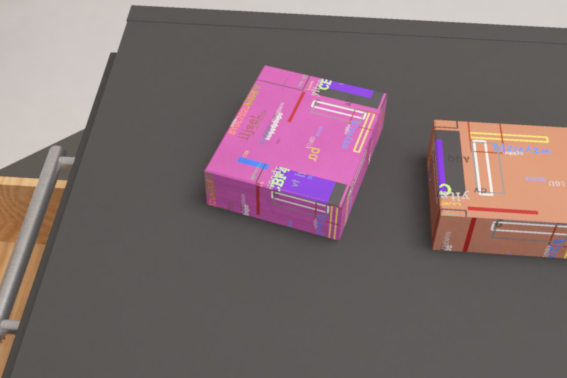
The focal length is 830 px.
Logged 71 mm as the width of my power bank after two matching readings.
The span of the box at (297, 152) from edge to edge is 75 mm.
